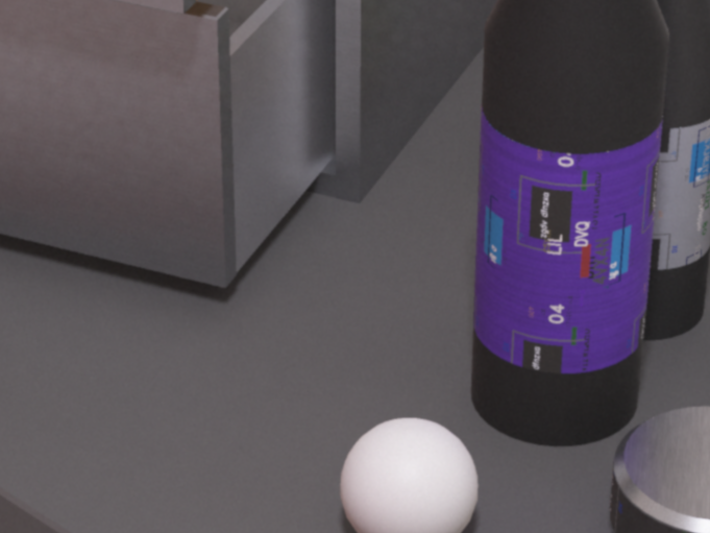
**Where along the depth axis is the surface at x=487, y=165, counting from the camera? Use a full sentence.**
Seen from the camera, the surface at x=487, y=165 lies at a depth of 99.5 cm.

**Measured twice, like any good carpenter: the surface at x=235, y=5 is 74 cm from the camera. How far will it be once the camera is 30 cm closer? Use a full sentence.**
Going by the figure you gave, it's 44 cm.

